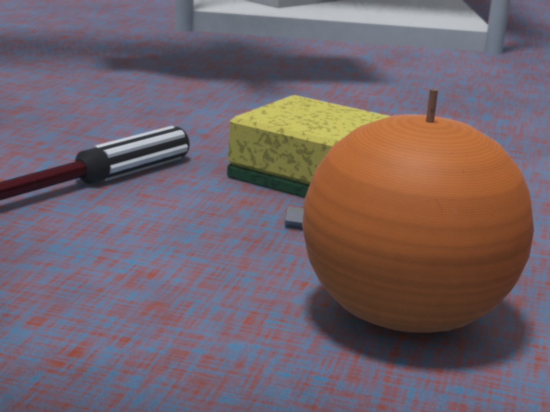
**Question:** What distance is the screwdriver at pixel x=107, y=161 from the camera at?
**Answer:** Depth: 446 mm.

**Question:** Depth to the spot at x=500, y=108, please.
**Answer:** I'd estimate 623 mm.

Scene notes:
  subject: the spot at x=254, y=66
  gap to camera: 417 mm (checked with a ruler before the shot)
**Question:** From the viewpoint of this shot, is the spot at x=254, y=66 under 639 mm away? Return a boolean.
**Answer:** True

